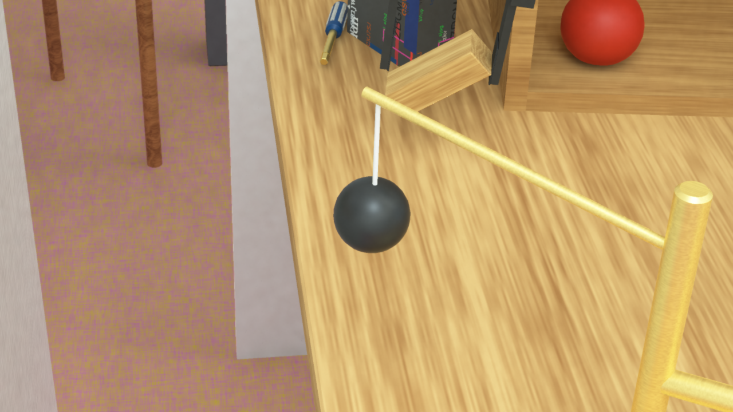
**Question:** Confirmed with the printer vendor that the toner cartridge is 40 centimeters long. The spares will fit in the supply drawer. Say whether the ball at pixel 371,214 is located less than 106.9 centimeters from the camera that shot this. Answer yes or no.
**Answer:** yes

